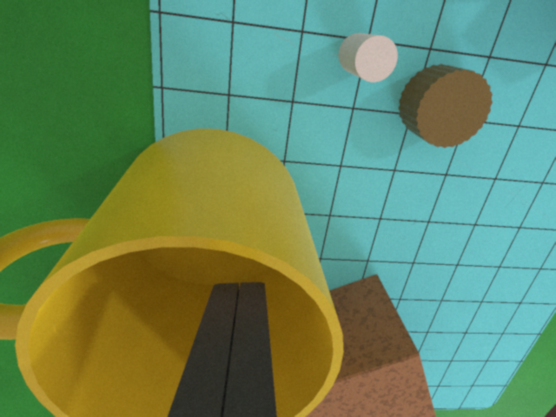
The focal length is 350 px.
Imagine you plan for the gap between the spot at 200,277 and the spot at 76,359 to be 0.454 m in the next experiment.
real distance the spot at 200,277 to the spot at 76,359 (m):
0.08
